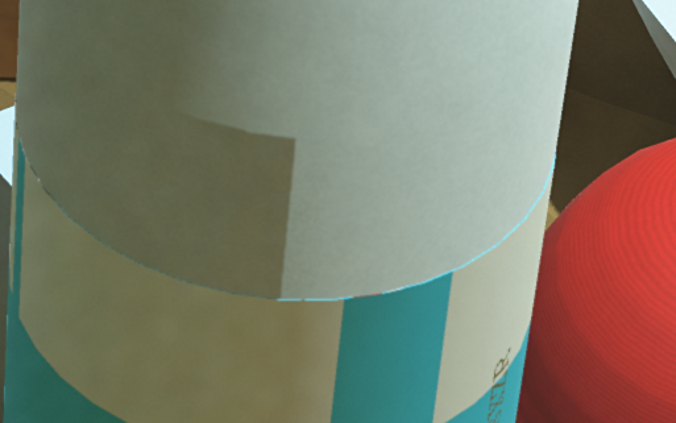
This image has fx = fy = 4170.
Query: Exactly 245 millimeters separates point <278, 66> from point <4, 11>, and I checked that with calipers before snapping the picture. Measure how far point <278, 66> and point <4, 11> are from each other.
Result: 245 millimeters
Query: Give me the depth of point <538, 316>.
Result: 628 millimeters
